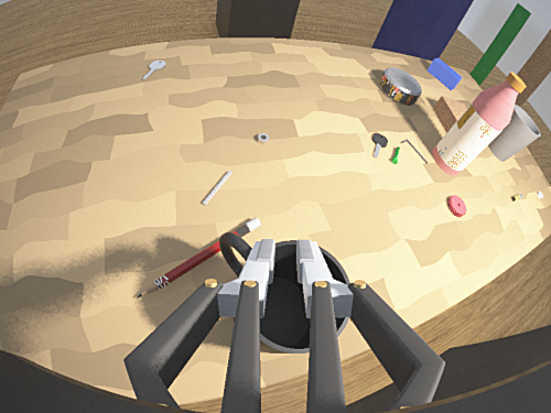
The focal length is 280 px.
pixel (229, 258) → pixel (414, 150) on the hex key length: 34.7cm
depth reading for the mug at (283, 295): 26.1cm
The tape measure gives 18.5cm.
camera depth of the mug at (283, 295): 18.5cm
